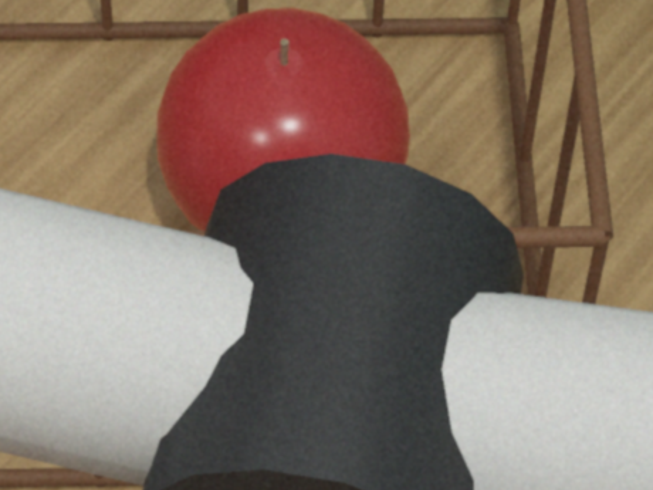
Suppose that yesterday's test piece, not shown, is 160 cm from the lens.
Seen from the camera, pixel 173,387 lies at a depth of 48 cm.
